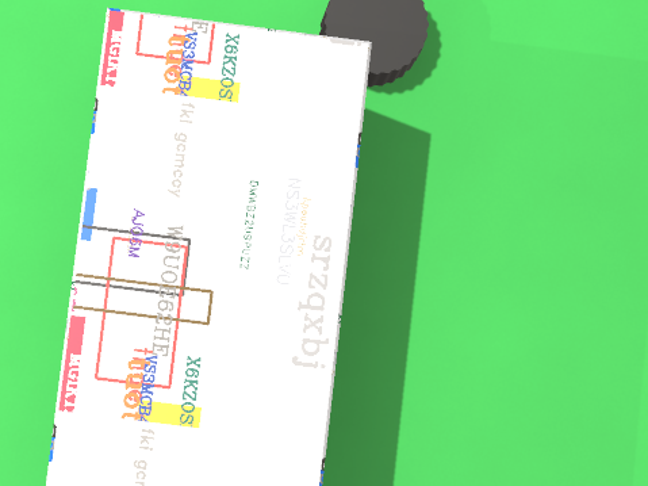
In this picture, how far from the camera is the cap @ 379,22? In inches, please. 33.1
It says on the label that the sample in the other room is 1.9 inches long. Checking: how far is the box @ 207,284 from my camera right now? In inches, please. 30.3
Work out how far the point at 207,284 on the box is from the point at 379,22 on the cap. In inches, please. 4.2
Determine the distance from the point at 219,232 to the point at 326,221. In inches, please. 1
